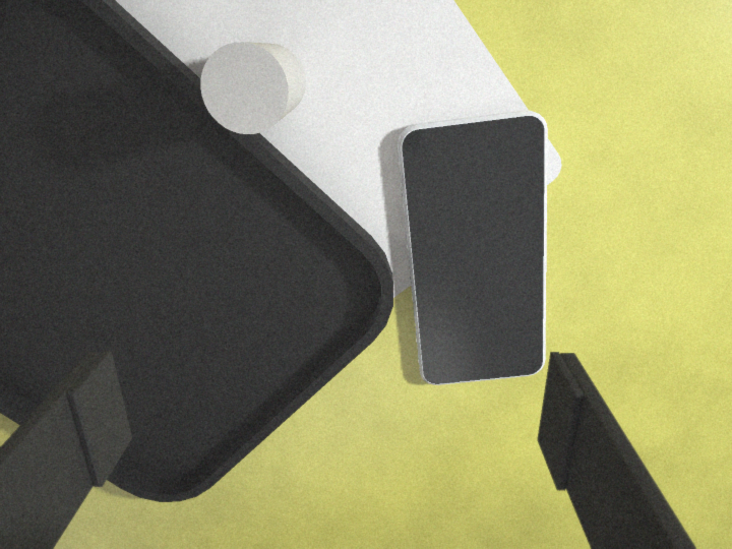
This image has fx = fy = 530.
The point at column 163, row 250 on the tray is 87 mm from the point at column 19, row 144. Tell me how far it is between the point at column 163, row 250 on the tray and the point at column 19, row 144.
87 mm
